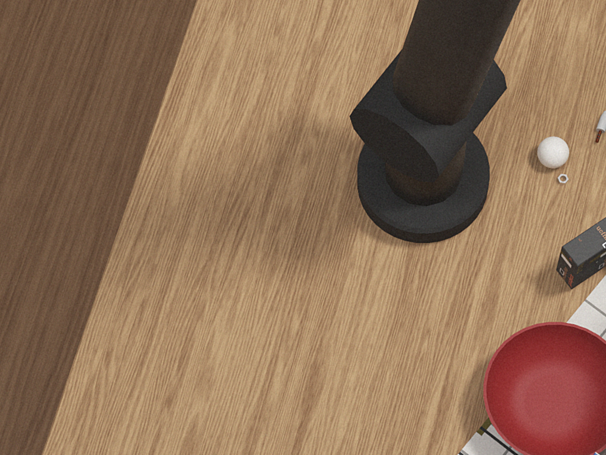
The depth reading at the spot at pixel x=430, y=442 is 2.1 m.
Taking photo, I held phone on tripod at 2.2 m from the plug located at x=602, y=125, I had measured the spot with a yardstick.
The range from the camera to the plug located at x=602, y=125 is 2.2 m.
